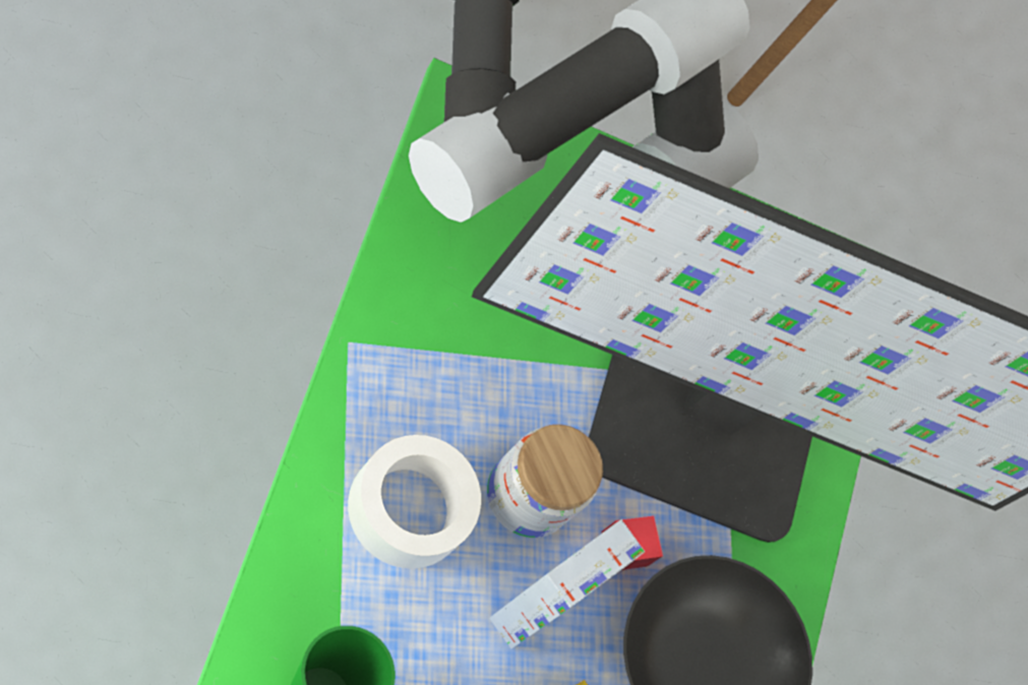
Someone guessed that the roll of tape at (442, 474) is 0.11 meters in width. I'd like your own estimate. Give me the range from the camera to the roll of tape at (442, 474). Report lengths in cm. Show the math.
True size ~ 11.0 cm
Opposite edges: (368, 462), (461, 542)
Apparent size = sqrt((461 - 368)**2 + (542 - 462)**2) = 123 px
Focal length ~ 2110 px
Distance = focal length * true size / apparent size = 2110 * 11.0 / 123 = 188.7 cm
